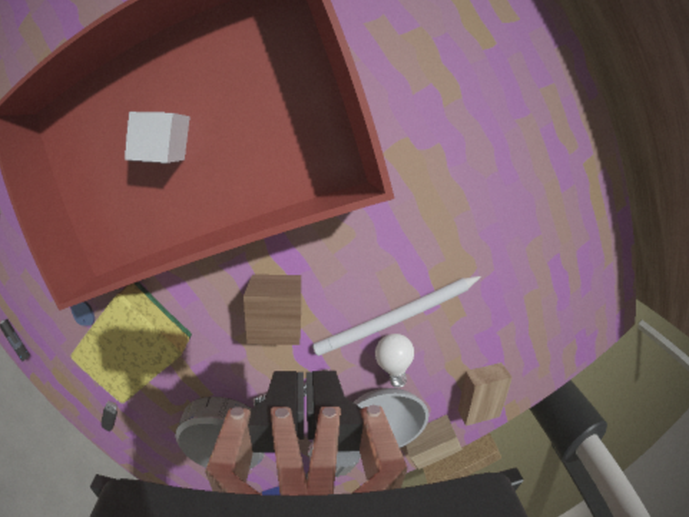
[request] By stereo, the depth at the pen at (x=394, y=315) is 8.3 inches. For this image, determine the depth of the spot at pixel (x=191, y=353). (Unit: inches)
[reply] 8.4 inches
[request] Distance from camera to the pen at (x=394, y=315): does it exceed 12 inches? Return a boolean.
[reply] False
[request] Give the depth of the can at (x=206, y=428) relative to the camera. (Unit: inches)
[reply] 8 inches
